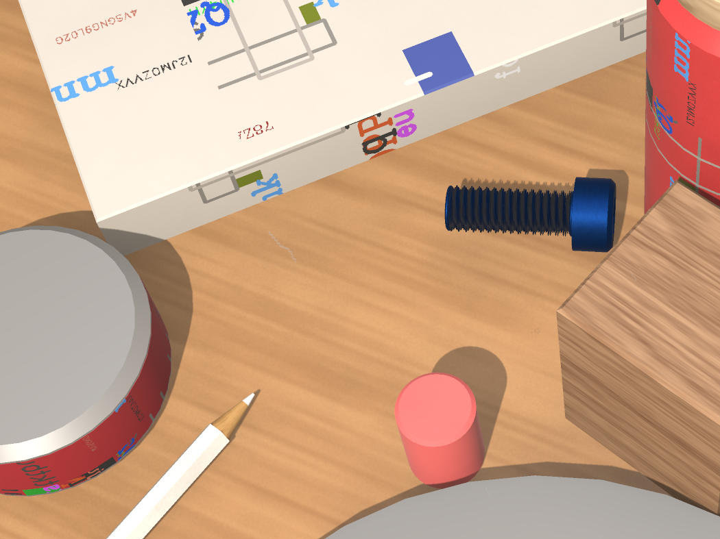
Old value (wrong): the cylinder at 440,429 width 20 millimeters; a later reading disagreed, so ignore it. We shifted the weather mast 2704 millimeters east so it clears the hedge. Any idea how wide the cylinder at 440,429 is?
~24 millimeters
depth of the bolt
~536 millimeters
